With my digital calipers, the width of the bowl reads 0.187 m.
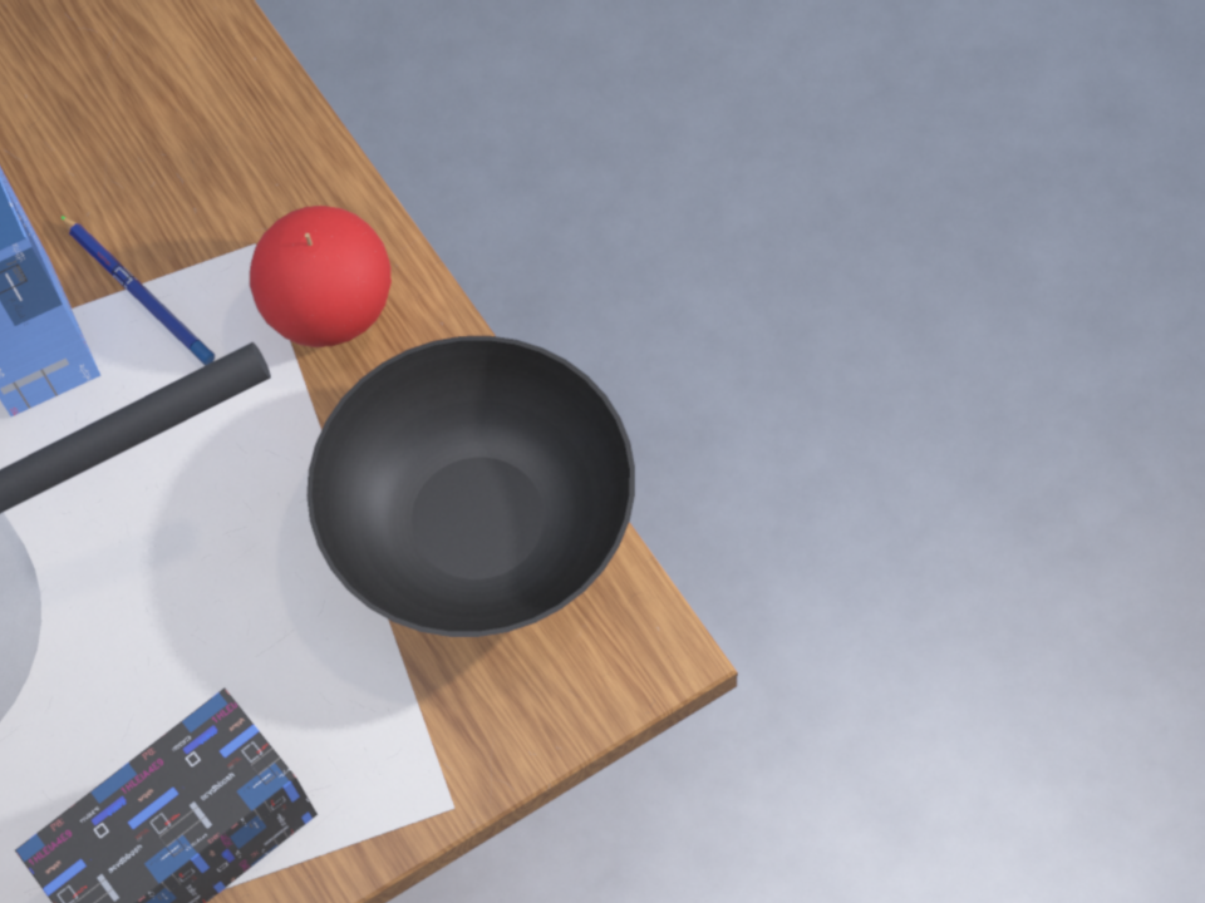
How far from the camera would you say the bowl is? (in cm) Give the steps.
Physical size: about 18.7 cm (from the question)
Endpoints: (308, 485), (634, 485)
Size in pixels = 634 - 308 = 326 px
Focal length: about 2240 px
Depth = focal length * physical size / size in pixels = 2240 * 18.7 / 326 = 128.5 cm
